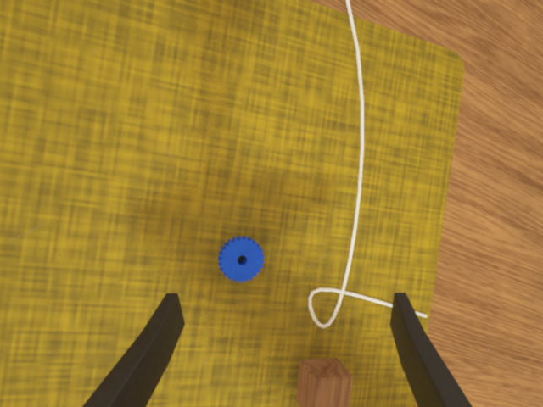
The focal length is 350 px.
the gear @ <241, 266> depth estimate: 11 inches
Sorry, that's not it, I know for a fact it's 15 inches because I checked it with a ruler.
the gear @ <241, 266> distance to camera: 15 inches
